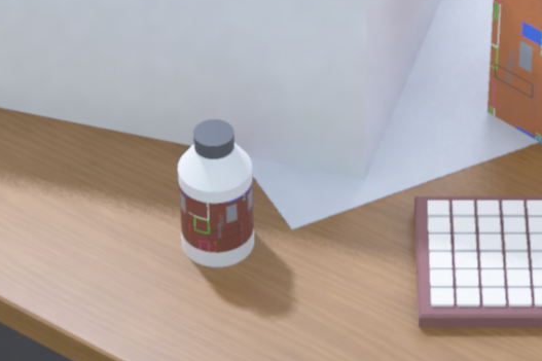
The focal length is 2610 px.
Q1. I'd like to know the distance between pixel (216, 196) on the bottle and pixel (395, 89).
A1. 0.23 metres

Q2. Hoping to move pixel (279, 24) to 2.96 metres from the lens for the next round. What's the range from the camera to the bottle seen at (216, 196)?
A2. 1.92 metres

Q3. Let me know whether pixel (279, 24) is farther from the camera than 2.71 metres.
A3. No

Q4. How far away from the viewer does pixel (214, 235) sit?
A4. 1.94 metres

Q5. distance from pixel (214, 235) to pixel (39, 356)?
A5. 1.16 metres

